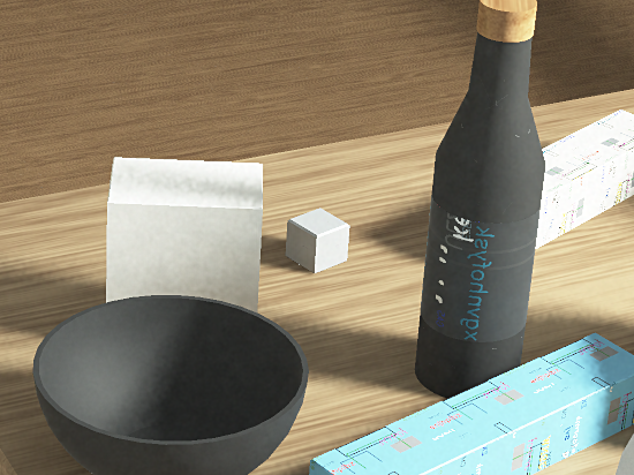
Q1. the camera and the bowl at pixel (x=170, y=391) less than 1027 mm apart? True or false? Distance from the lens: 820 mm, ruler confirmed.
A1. true

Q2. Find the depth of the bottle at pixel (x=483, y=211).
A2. The depth is 801 mm.

